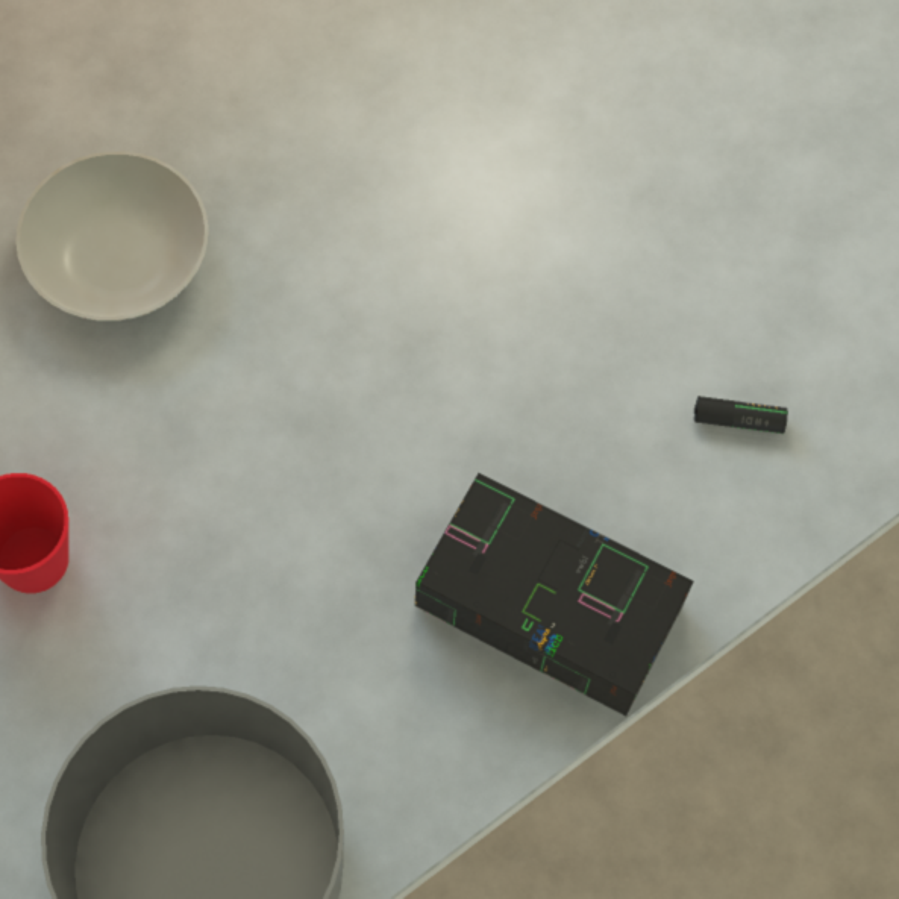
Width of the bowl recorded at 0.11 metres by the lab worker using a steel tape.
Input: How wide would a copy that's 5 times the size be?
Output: 0.55 metres
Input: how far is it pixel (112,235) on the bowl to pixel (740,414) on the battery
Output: approximately 0.38 metres
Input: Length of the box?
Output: approximately 0.13 metres
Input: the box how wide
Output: approximately 0.08 metres
